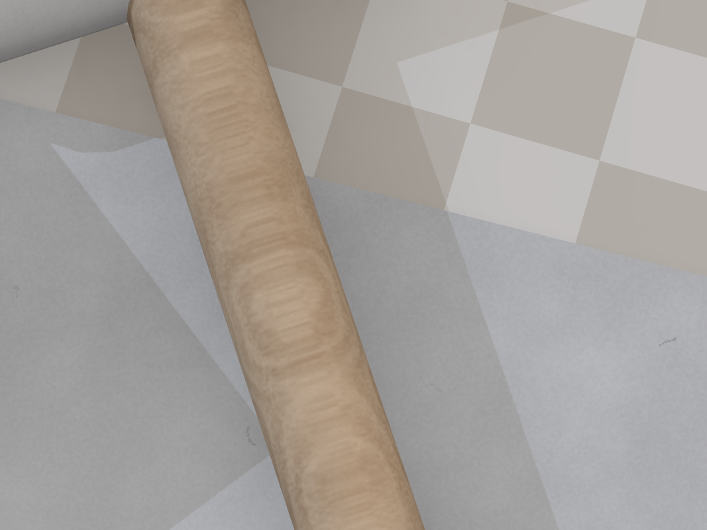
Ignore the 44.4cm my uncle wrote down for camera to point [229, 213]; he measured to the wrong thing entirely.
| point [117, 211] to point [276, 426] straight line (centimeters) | 6.4 |
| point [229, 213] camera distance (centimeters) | 53.4 |
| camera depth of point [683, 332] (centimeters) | 55.1 |
